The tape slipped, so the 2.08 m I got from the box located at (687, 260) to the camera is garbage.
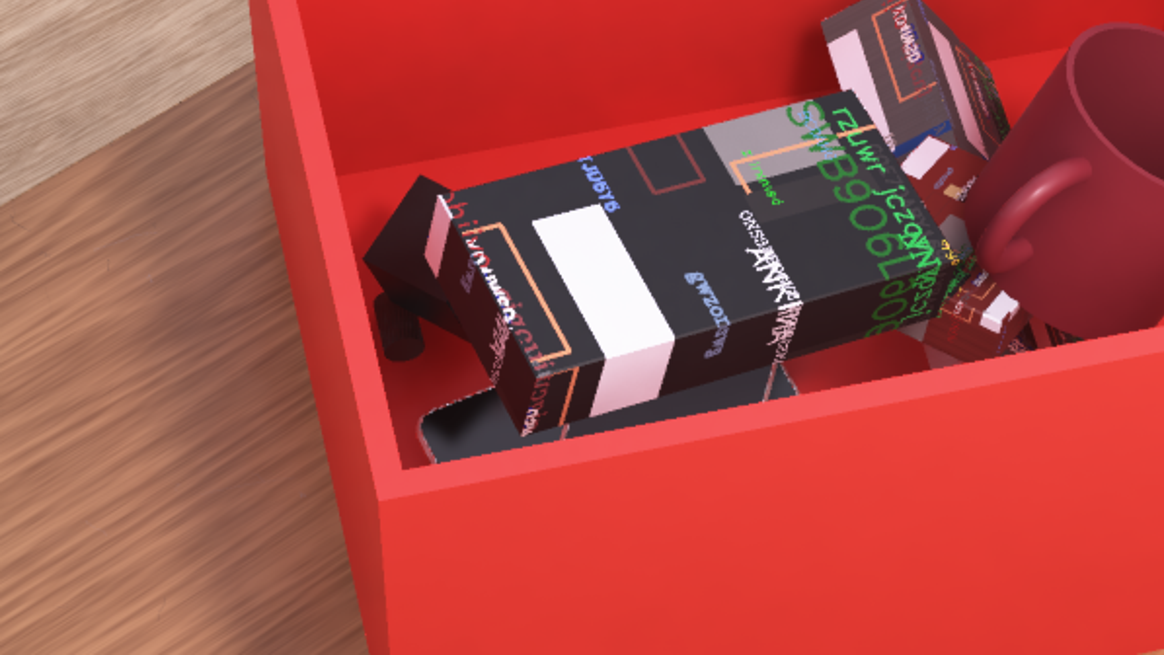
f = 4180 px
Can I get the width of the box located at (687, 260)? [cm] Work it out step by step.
Distance: about 151.9 cm
Opposite edges: (657, 138), (726, 378)
Size in pixels = sqrt((726 - 657)^2 + (378 - 138)^2) = 250 px
Actual size = distance * size in pixels / focal length = 151.9 * 250 / 4180 = 9.1 cm
